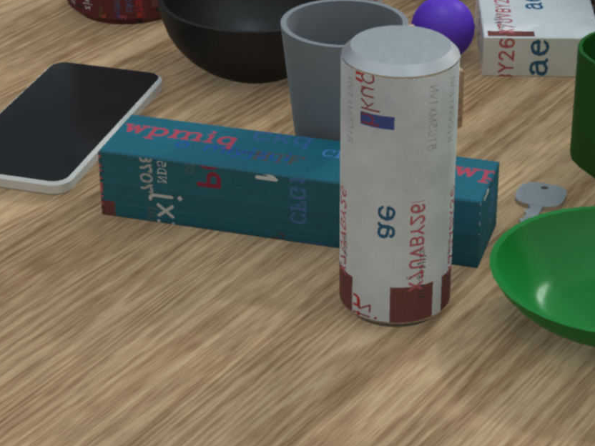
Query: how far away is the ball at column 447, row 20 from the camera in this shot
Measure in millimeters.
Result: I'd say 1079mm.
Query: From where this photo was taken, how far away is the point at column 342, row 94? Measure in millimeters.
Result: About 792mm from the camera.
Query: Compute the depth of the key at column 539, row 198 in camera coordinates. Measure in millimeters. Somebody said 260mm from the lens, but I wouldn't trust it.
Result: Its depth is about 937mm.
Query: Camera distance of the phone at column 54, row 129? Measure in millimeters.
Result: That's 1002mm.
